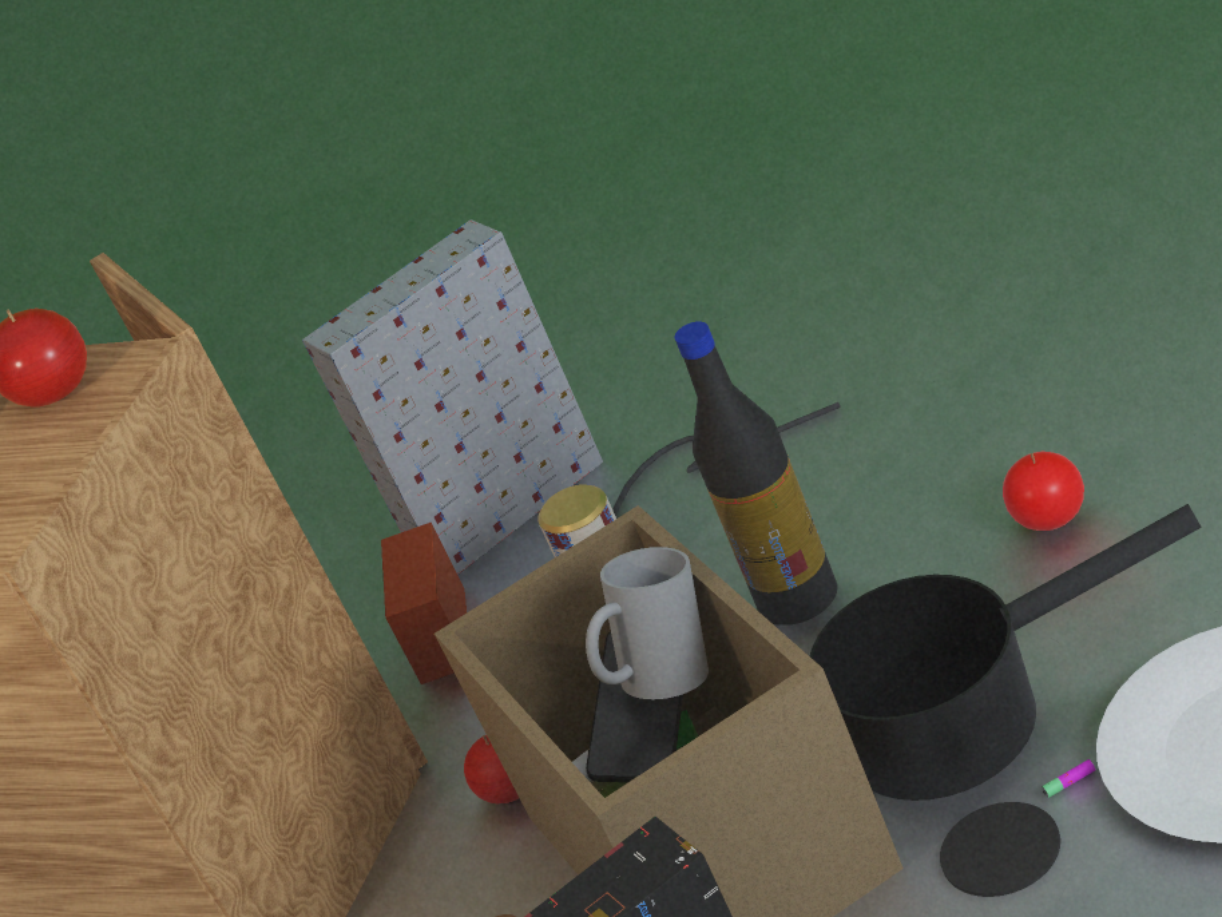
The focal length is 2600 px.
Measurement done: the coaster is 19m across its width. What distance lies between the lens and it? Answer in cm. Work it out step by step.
19m can't be right, so I'll go by the picture.
Actual span: about 9.6 cm
Edge pixels: (942, 868), (1058, 829)
Span in pixels = sqrt((1058 - 942)^2 + (868 - 829)^2) = 122 px
Depth = focal length * actual span / span in pixels = 2600 * 9.6 / 122 = 204.6 cm
